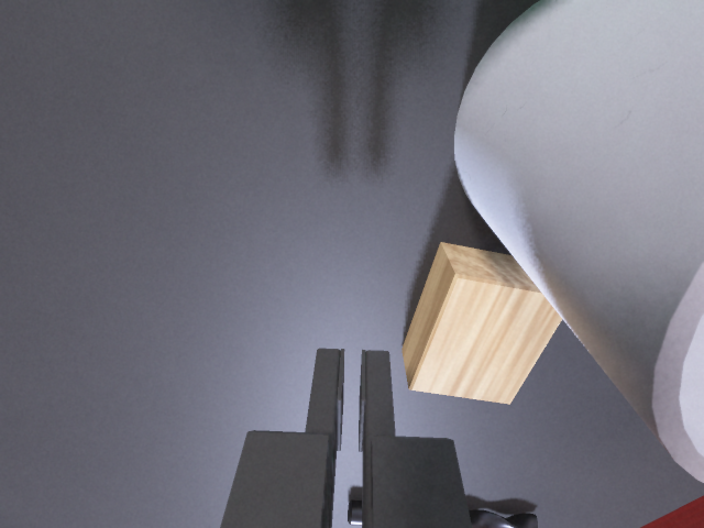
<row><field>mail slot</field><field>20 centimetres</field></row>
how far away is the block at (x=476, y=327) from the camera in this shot About 12.7 centimetres.
